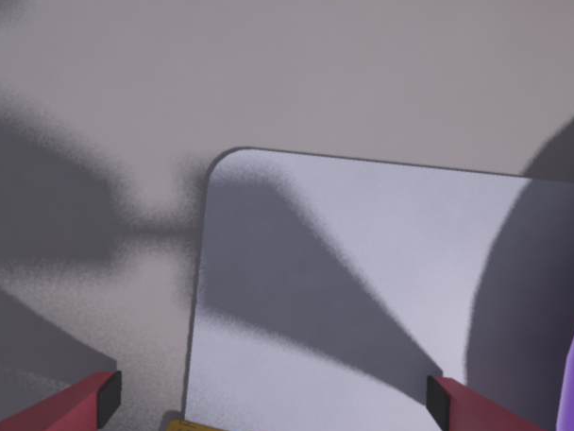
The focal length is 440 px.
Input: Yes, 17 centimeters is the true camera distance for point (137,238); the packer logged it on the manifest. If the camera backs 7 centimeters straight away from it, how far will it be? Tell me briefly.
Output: That comes to 24 centimeters.
